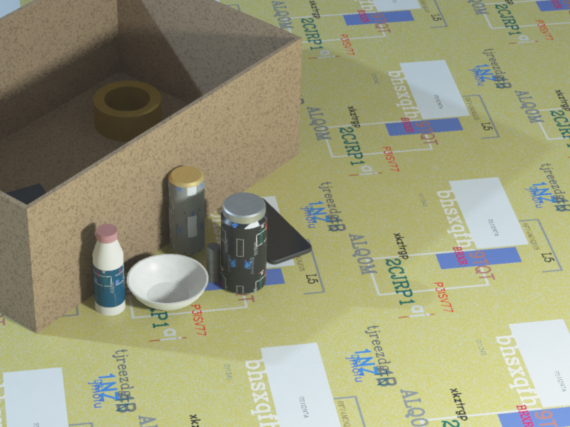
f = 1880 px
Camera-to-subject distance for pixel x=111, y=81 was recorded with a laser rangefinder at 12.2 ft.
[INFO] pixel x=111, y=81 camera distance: 12.2 ft
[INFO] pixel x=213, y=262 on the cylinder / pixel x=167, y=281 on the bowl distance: 0.3 ft
